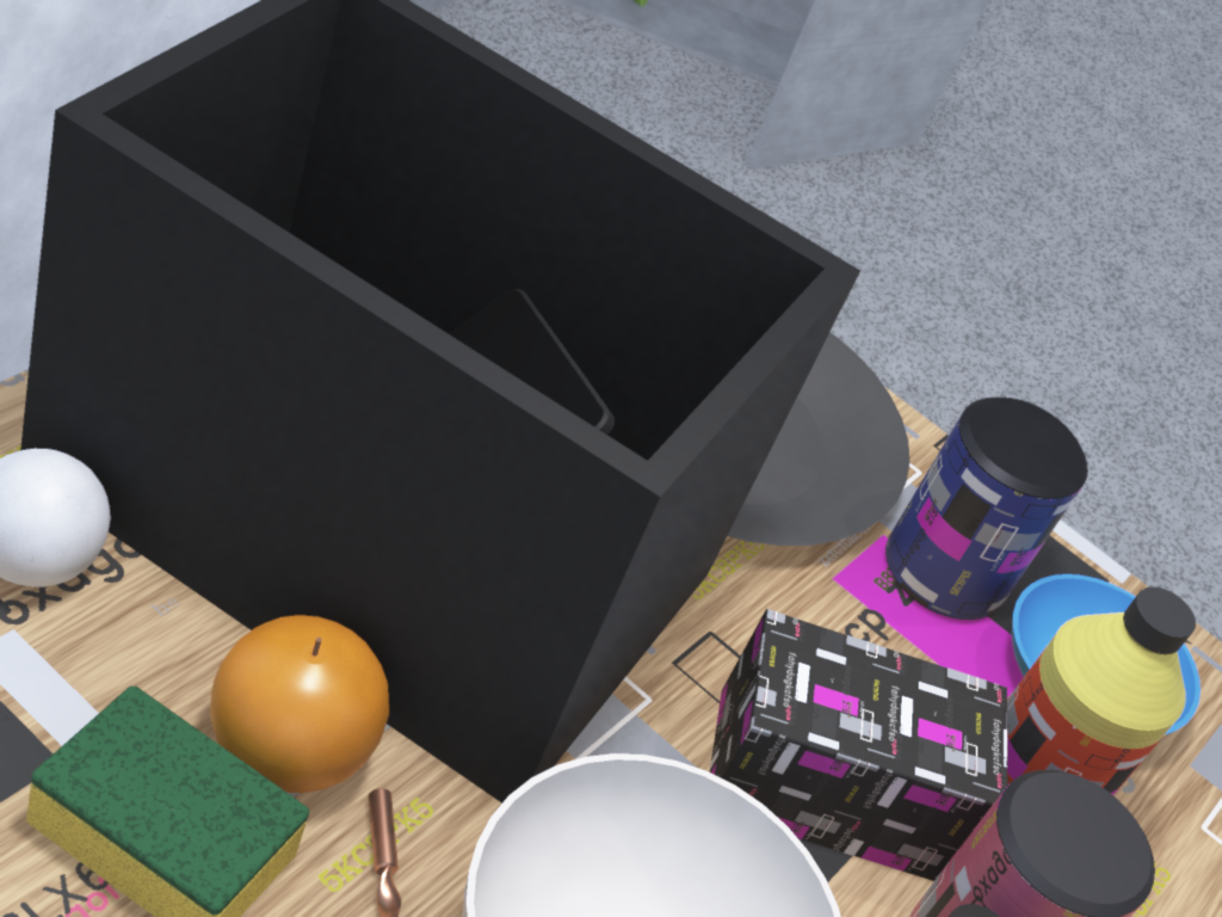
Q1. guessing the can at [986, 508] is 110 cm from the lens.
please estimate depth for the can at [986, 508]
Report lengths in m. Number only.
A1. 0.968

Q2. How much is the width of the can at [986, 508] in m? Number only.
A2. 0.072

